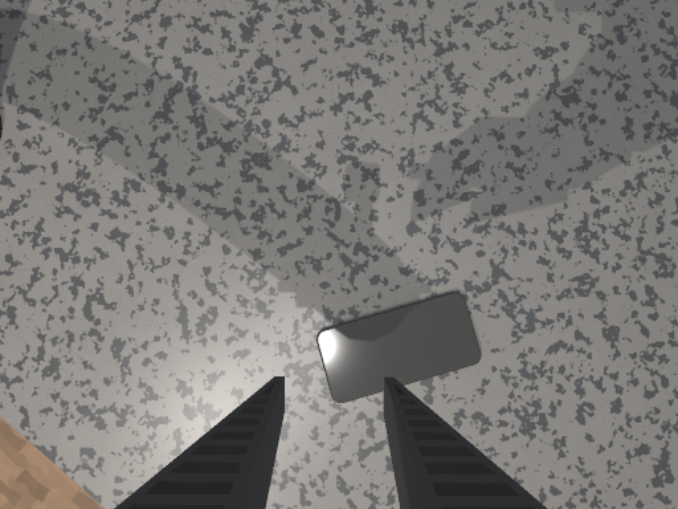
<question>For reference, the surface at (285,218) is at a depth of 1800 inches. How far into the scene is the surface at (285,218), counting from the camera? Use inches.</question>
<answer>I think there's been a mix-up: it looks like 14.4 inches, not 1800 inches.</answer>
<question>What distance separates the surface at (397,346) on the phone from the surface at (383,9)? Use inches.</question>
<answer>13.4 inches</answer>
